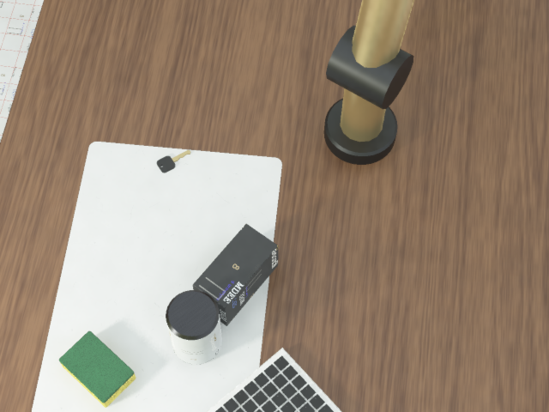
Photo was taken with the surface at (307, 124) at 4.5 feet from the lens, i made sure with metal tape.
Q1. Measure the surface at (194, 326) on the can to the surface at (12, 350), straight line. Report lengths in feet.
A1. ~0.8 feet

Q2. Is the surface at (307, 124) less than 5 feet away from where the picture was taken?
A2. yes

